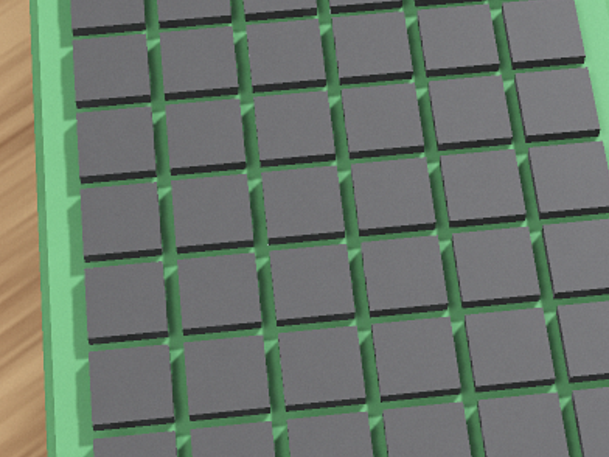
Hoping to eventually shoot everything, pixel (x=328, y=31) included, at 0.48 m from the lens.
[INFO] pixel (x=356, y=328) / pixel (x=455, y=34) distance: 0.075 m
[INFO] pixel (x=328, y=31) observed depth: 0.463 m
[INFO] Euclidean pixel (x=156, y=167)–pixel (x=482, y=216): 0.07 m
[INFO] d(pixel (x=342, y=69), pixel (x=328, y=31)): 0.013 m
